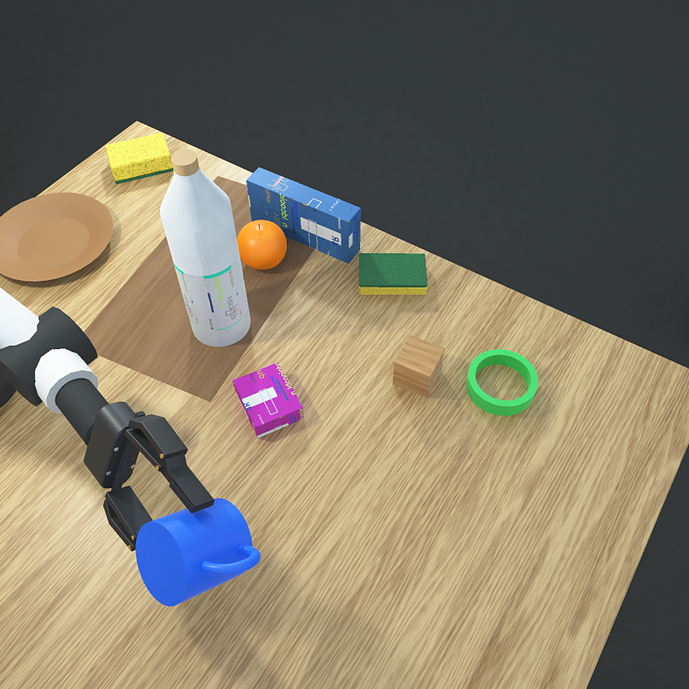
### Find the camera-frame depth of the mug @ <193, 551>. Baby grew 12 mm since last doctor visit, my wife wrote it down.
Somewhere near 656 mm.

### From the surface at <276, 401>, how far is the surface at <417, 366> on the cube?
roughly 195 mm

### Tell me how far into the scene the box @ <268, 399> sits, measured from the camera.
The depth is 972 mm.

